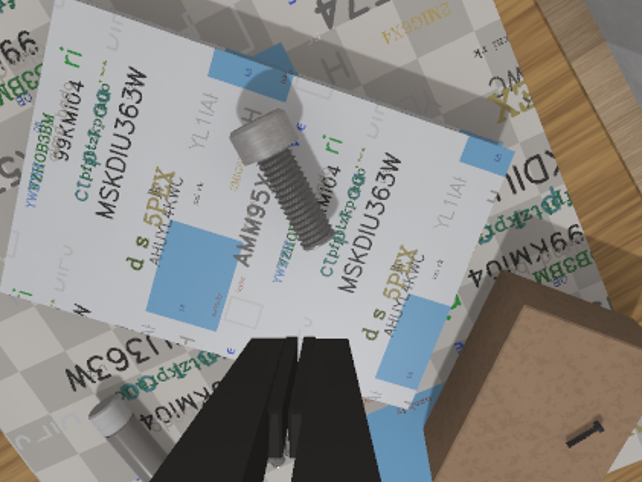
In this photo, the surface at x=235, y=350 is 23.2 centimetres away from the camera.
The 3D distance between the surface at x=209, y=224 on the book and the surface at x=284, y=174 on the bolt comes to 4 centimetres.
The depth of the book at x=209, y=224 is 21.6 centimetres.
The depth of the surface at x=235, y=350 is 23.2 centimetres.
